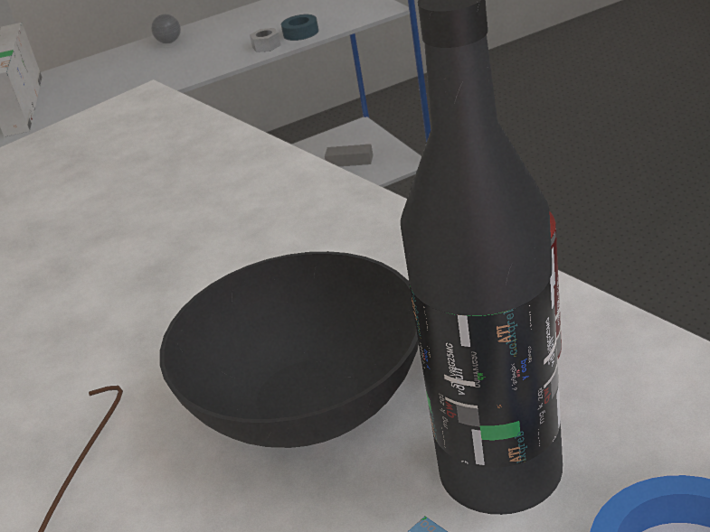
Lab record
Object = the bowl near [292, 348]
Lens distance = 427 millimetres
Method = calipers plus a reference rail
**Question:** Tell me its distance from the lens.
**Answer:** 427 millimetres.

